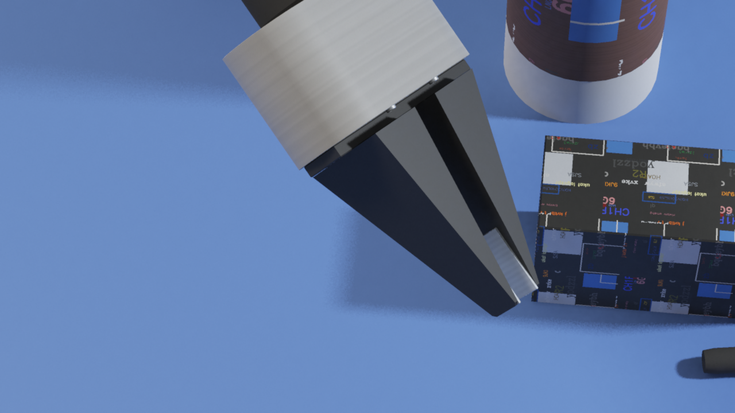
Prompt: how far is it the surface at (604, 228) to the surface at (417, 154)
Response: 209 millimetres

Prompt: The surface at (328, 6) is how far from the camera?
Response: 1170 millimetres

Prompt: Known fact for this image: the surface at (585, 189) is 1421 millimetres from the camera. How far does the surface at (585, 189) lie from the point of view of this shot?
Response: 1421 millimetres

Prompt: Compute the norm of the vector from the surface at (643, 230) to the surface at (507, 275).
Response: 169 millimetres

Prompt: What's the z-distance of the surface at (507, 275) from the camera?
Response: 1258 millimetres

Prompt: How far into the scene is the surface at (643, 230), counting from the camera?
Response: 1406 millimetres

